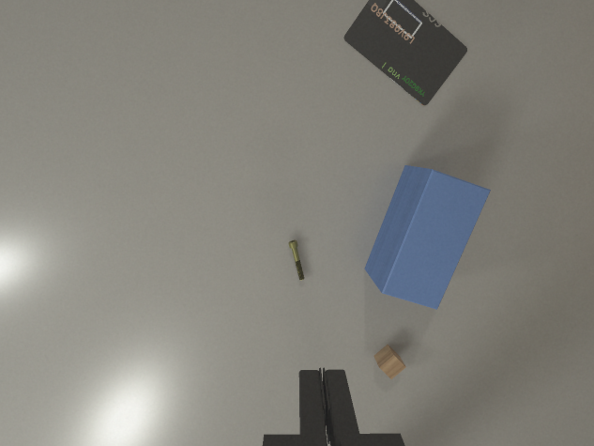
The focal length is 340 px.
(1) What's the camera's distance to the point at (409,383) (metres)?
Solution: 0.339m.
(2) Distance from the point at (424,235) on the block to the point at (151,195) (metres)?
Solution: 0.218m.
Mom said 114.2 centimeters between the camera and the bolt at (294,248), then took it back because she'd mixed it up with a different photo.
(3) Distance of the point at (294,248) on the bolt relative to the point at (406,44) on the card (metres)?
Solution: 0.186m.
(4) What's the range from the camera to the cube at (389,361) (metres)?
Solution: 0.312m.
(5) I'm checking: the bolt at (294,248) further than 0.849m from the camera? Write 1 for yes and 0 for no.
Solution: 0
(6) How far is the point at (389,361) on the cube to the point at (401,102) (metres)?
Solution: 0.225m.
